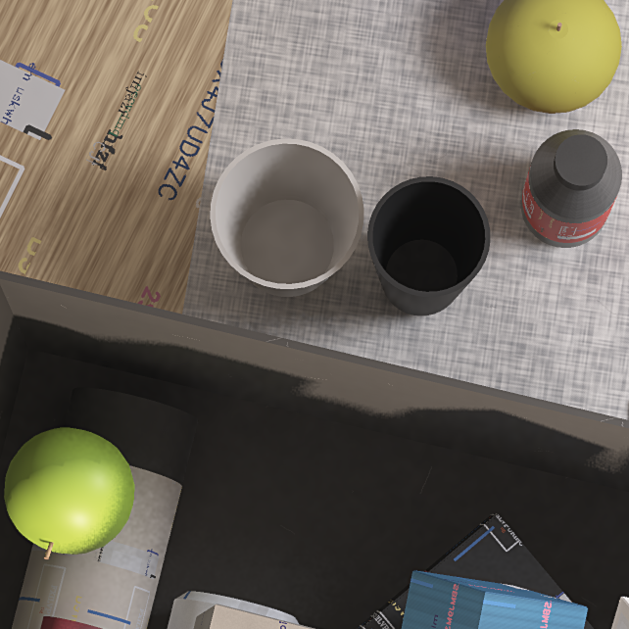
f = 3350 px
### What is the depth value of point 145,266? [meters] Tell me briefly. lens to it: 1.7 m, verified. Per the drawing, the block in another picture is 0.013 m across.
Using the given value, 1.7 m.

